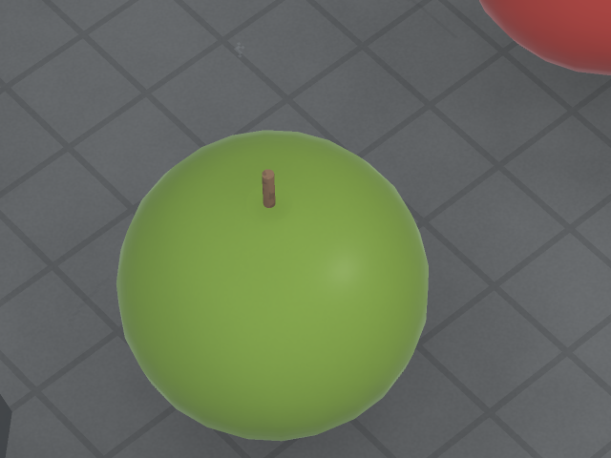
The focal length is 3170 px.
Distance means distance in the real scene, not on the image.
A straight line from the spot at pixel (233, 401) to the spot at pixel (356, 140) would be 10.2 cm long.
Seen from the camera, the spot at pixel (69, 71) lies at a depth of 74.4 cm.
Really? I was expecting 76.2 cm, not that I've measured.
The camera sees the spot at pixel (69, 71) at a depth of 74.4 cm.
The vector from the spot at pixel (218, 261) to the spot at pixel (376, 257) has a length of 3.3 cm.
